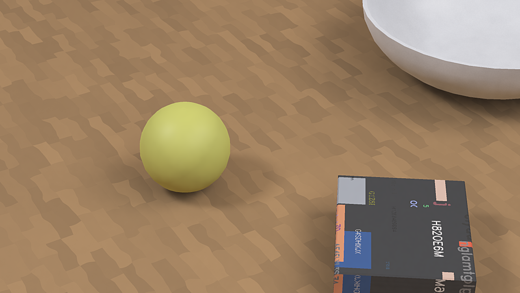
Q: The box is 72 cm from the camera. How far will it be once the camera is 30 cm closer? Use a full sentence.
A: Going by the figure you gave, it's 42 cm.
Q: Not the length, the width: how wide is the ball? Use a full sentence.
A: Width-wise, the ball comes in at 6.1 cm.
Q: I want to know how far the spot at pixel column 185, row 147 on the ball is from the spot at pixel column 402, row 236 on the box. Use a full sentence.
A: The distance from the spot at pixel column 185, row 147 on the ball to the spot at pixel column 402, row 236 on the box is 15.7 cm.
